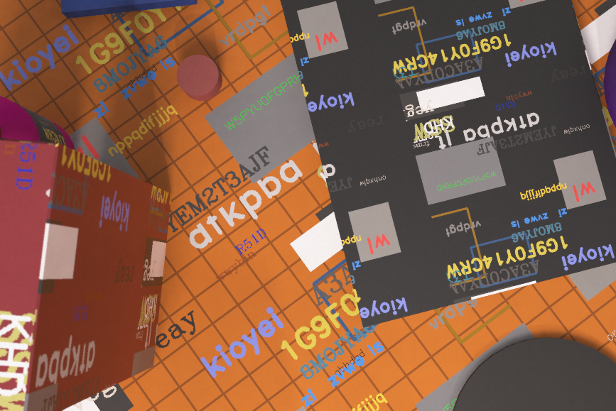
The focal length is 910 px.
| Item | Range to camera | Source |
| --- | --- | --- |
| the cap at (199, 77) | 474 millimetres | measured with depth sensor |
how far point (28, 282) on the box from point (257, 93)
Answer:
221 millimetres.
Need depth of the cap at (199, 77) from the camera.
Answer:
474 millimetres.
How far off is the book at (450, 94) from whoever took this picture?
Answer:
471 millimetres.
